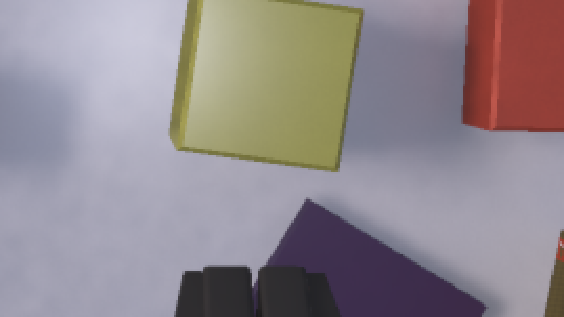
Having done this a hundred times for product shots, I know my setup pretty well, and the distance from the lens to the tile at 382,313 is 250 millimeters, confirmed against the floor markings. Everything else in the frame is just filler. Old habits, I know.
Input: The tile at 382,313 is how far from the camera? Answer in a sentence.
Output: Along the camera's viewing axis, the tile at 382,313 is 250 millimeters out.
